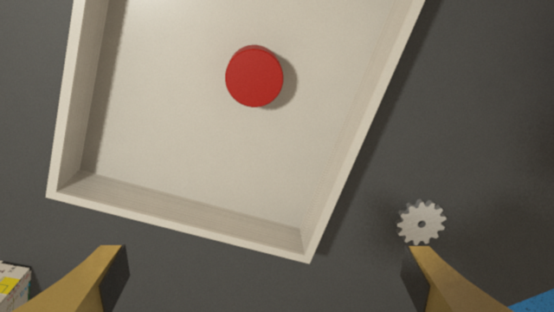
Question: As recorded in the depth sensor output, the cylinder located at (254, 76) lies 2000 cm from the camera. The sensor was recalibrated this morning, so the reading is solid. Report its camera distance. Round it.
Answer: That 2000 cm doesn't fit this picture. I'd estimate 30 cm.

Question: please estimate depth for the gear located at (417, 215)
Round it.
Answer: approx. 39 cm

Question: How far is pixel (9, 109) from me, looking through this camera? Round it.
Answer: approx. 33 cm

